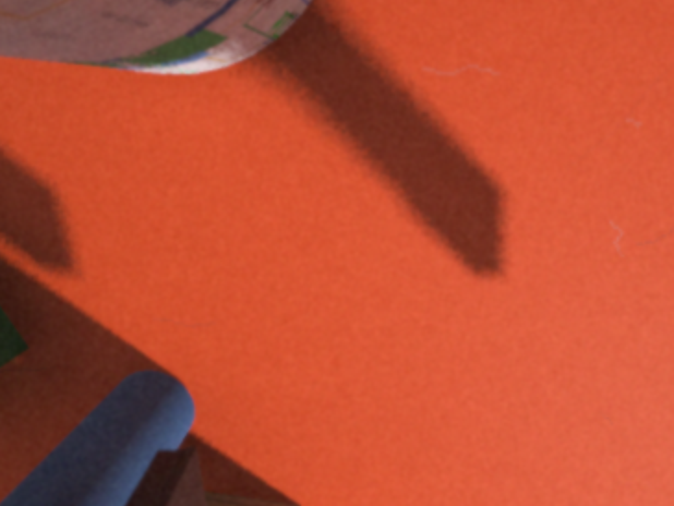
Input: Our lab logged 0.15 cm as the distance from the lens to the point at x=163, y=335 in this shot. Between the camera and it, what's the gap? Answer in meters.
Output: It looks closer to 0.15 metres, so I'd double-check that 0.15 cm.
